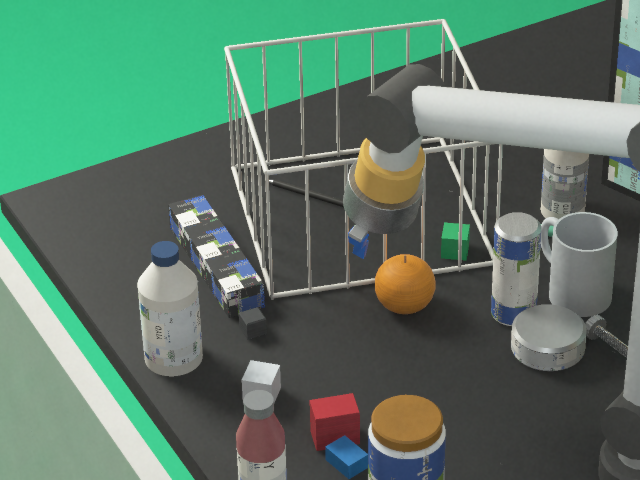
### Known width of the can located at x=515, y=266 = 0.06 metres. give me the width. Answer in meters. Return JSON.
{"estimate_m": 0.06}

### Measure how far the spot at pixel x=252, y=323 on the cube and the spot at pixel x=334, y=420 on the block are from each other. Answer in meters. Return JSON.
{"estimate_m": 0.24}

